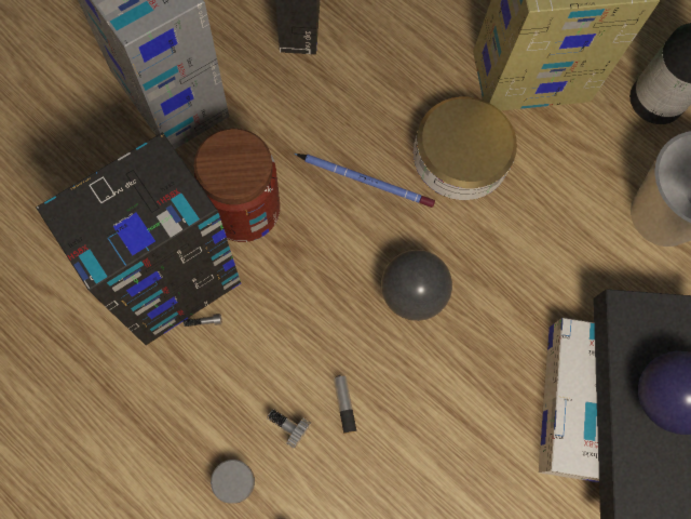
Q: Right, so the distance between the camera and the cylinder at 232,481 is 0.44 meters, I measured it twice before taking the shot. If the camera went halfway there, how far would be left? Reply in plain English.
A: That would be 0.22 meters.
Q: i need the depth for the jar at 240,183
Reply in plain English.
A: Depth: 0.433 meters.
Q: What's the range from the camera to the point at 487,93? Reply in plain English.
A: The depth is 0.525 meters.
